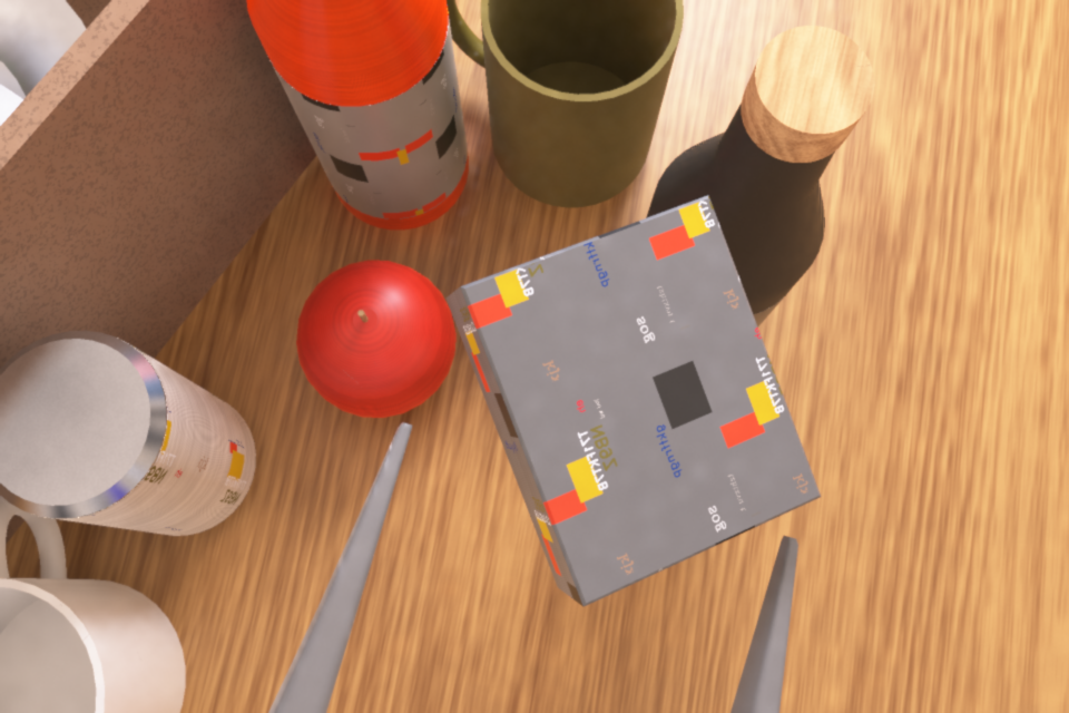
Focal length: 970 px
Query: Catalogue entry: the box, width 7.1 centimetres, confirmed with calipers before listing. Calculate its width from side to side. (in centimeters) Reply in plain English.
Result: 7.1cm, going by the figure you gave.
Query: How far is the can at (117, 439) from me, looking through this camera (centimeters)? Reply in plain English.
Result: 33.5cm from the camera.
